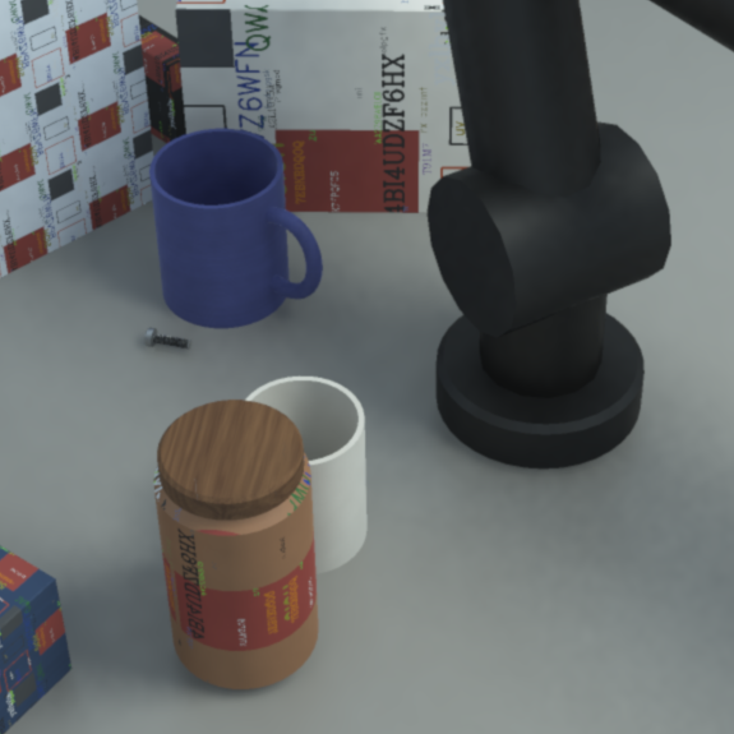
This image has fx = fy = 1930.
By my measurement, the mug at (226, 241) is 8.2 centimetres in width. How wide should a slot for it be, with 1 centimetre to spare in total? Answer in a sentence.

Going by the figure you gave, it's 9.2 centimetres.

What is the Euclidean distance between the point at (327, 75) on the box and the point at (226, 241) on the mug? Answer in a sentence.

I get 12.2 centimetres.

